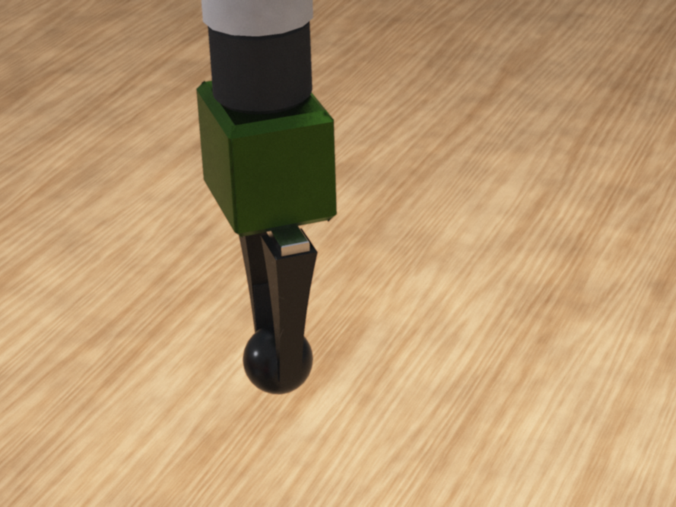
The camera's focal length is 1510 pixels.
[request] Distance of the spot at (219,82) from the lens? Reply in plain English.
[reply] The spot at (219,82) is at a depth of 29.7 inches.
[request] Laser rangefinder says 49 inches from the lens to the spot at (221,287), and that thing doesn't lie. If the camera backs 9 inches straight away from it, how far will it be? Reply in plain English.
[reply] It works out to 58 inches.
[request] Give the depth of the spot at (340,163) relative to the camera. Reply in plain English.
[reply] The range from the camera to the spot at (340,163) is 57.2 inches.
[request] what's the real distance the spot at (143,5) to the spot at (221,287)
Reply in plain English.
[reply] Measured in 3D, the distance from the spot at (143,5) to the spot at (221,287) is 27.6 inches.
